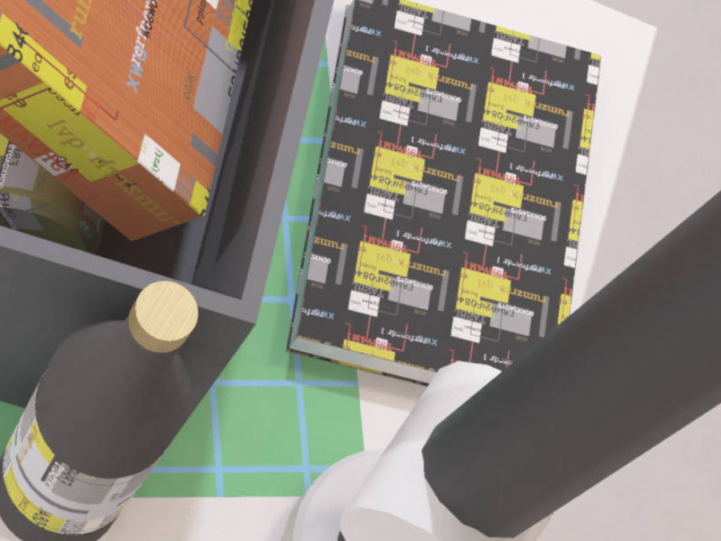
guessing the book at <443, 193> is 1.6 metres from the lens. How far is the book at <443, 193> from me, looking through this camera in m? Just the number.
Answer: 1.53
